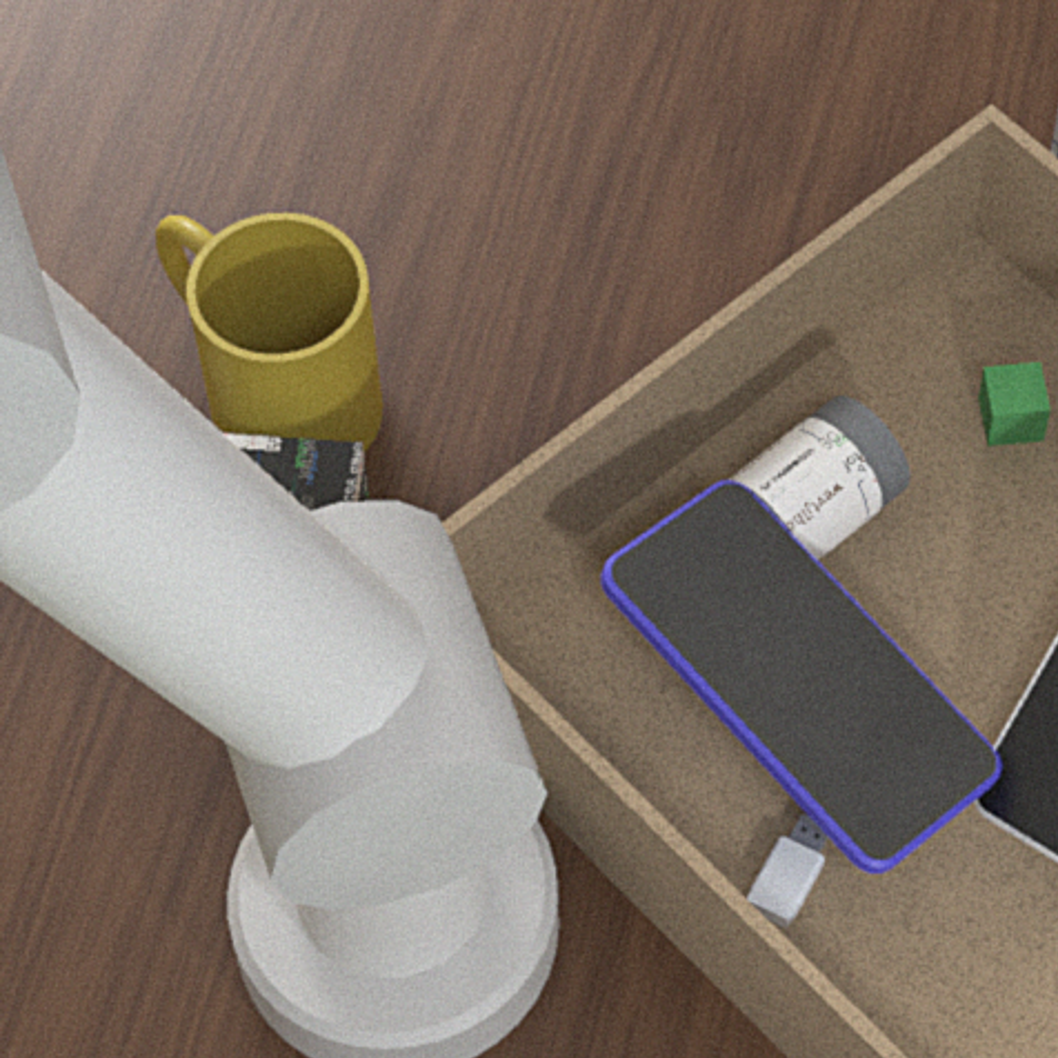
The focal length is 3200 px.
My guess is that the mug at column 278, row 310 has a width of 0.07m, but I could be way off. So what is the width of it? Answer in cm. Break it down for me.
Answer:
Distance from the camera ≈ 115.3 cm
Edges: (196, 342), (373, 321)
Span in the image = √((373 − 196)² + (342 − 321)²) = 178 px
True span = distance from the camera × span in the image / focal length = 115.3 × 178 / 3200 = 6.4 cm
